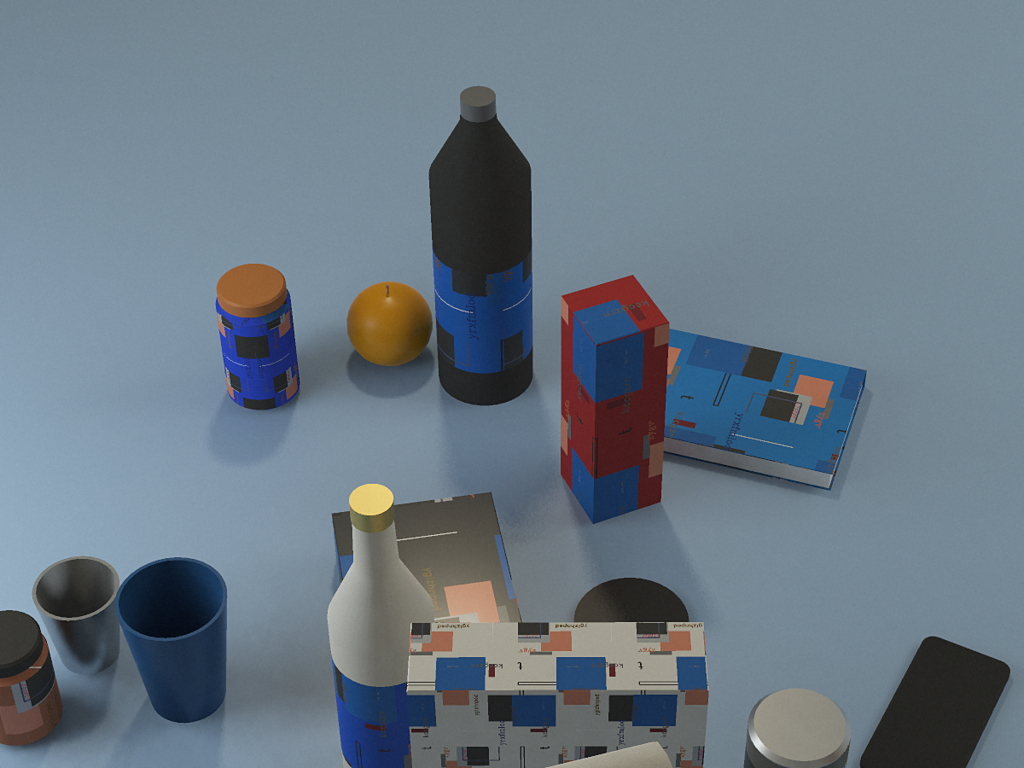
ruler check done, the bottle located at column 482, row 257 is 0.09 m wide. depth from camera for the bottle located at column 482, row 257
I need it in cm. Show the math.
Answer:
Actual size = 9.0 cm (as stated)
Edge pixels: (432, 246), (531, 245)
Size in the image = sqrt((531 - 432)^2 + (246 - 245)^2) = 99 px
Focal length ≈ 2110 px
Depth = focal length * actual size / size in the image = 2110 * 9.0 / 99 = 191.8 cm
